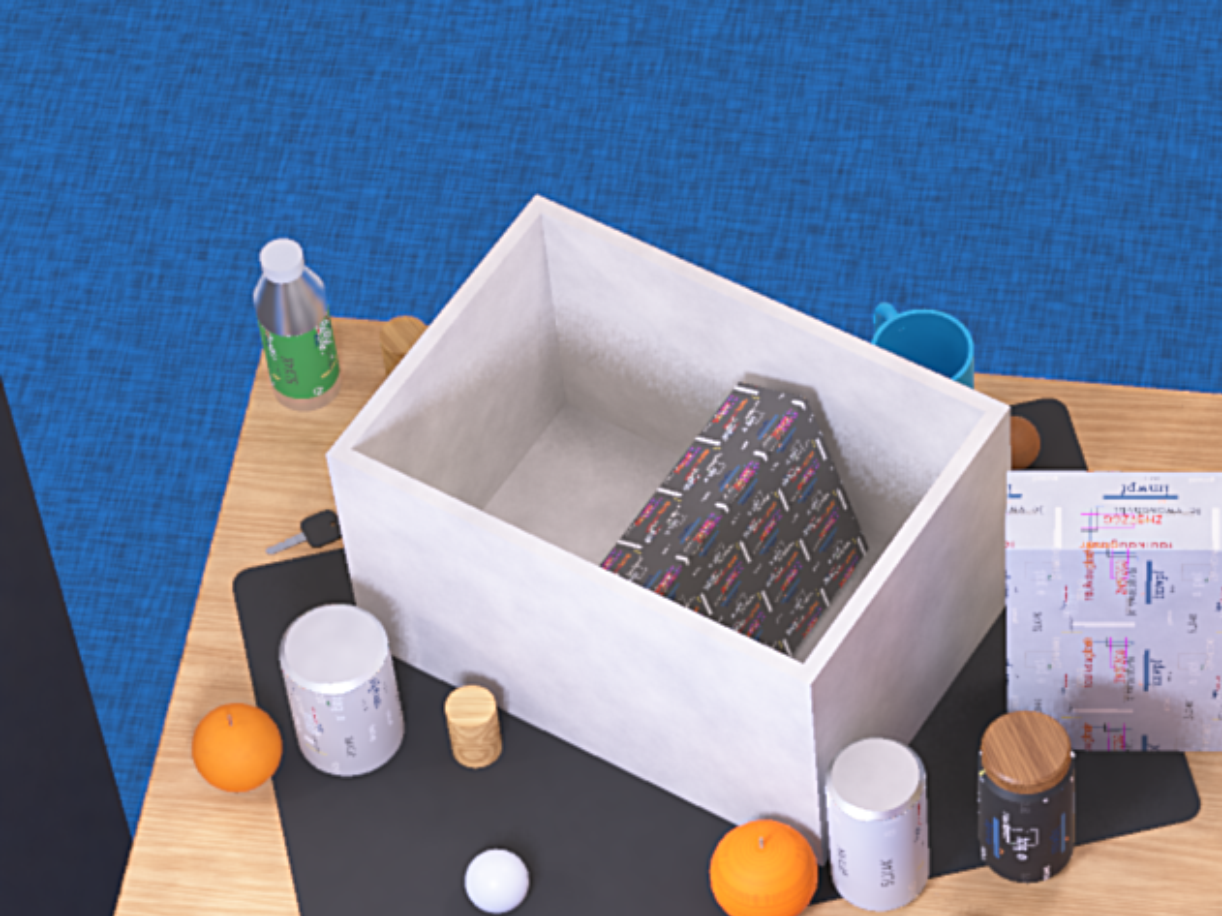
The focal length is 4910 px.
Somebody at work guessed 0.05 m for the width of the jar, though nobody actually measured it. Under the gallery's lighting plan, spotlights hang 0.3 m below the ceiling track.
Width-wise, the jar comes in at 0.06 m.
